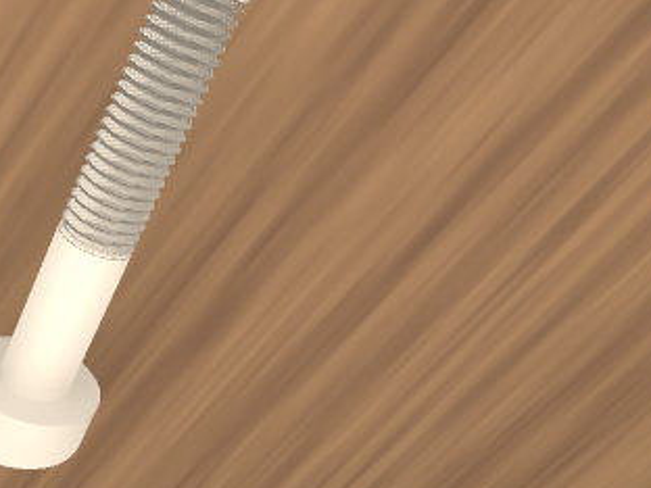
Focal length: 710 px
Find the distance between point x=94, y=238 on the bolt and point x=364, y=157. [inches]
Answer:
Roughly 1.8 in
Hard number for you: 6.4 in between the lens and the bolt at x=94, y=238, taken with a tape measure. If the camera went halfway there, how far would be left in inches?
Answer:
3.2 in
